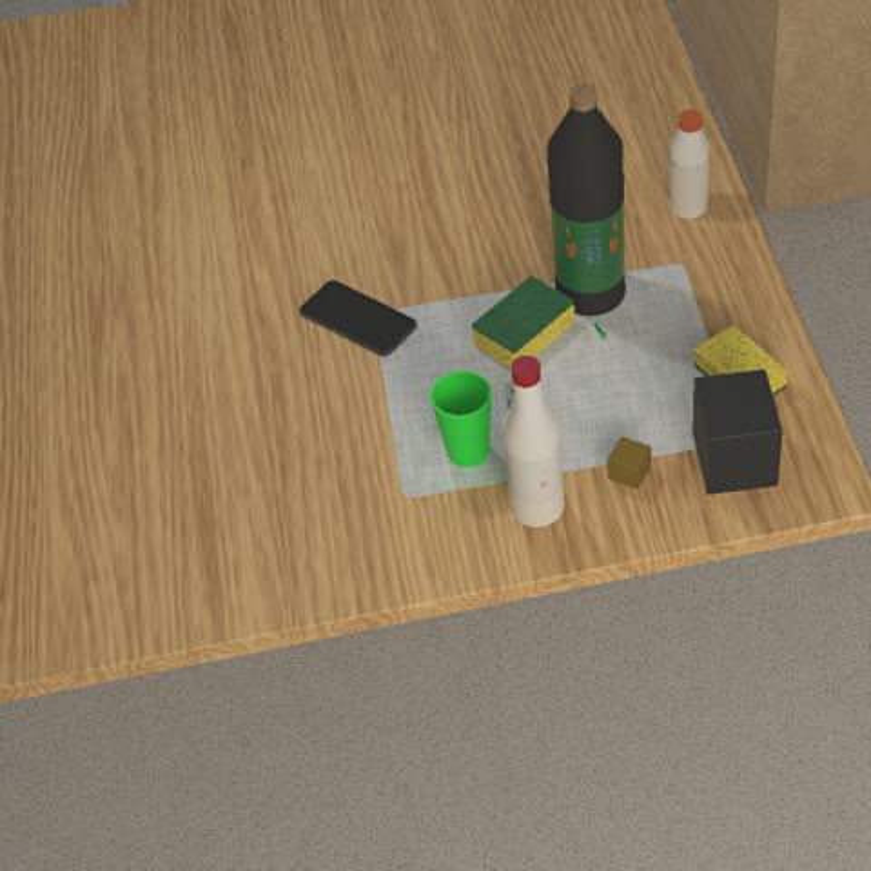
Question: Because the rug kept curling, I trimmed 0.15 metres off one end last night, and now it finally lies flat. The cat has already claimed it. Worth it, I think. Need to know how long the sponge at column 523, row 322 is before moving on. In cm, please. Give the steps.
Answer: Depth ≈ 202.5 cm
Edges: (487, 353), (559, 293)
Size in pixels = √((559 - 487)² + (353 - 293)²) = 94 px
Focal length ≈ 1670 px
Physical size = depth × size in pixels / focal length = 202.5 × 94 / 1670 = 11.4 cm
